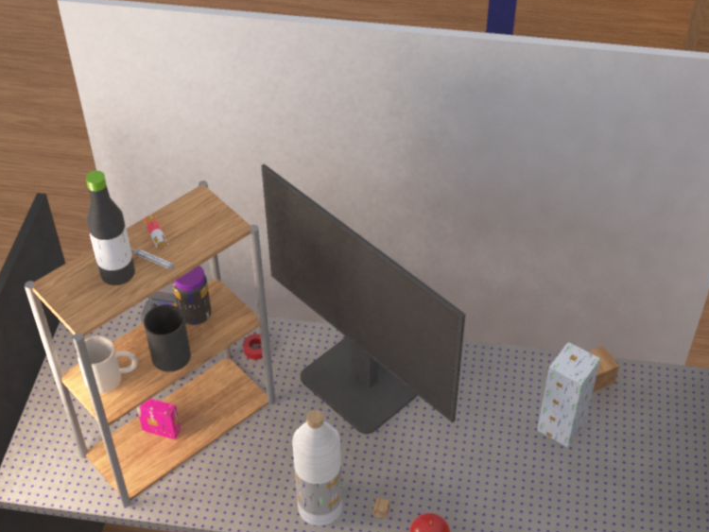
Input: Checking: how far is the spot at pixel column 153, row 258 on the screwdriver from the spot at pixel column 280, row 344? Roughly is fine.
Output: 2 ft
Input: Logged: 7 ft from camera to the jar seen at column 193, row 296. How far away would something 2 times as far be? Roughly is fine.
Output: 14 ft
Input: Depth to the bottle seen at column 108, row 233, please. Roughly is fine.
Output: 6 ft
